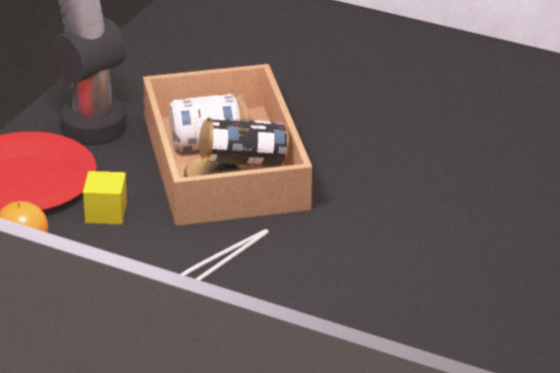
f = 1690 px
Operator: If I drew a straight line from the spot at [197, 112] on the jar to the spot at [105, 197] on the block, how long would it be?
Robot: about 0.23m
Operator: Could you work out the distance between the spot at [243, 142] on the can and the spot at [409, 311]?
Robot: about 0.37m
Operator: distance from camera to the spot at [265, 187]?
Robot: about 2.43m
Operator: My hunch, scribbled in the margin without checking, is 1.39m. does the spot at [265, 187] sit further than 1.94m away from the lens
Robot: yes
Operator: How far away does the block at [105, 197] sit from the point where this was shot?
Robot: about 2.41m
